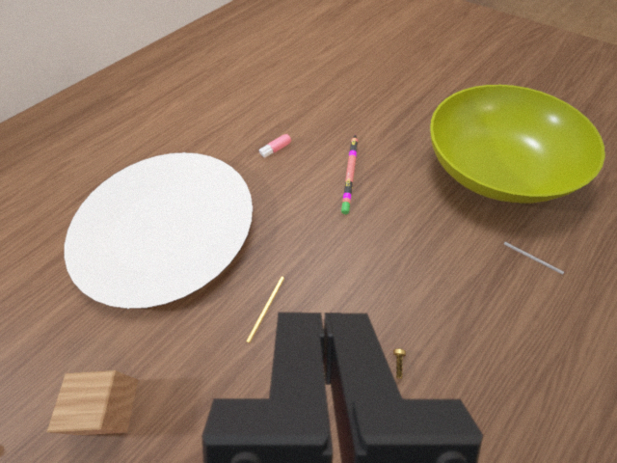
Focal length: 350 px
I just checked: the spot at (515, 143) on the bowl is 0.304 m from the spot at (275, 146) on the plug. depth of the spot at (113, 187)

The depth is 0.424 m.

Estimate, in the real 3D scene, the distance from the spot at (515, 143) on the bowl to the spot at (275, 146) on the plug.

It's 0.304 m, as stated.

